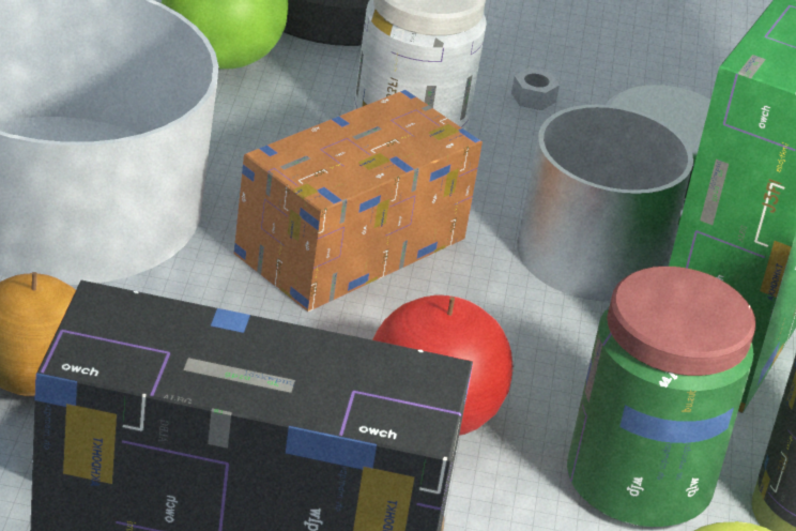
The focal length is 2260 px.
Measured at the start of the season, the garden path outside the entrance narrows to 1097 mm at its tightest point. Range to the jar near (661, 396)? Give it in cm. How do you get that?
Physical size: about 7.6 cm
Opposite edges: (586, 378), (736, 415)
Apparent size = sqrt((736 - 586)^2 + (415 - 378)^2) = 154 px
Depth = focal length * physical size / apparent size = 2260 * 7.6 / 154 = 111.5 cm
